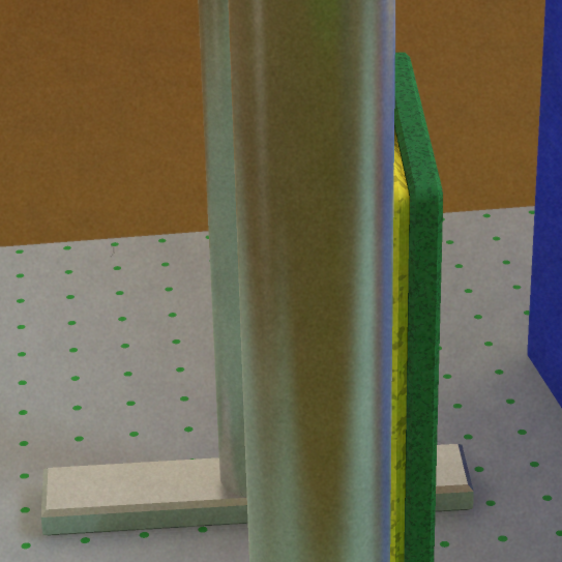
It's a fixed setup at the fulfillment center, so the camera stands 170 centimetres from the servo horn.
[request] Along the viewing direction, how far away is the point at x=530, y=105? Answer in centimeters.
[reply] 285.2 cm.
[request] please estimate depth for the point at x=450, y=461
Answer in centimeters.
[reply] 76.6 cm.
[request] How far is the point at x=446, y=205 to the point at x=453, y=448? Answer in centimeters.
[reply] 184.9 cm.
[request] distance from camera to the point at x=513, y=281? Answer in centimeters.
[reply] 90.1 cm.
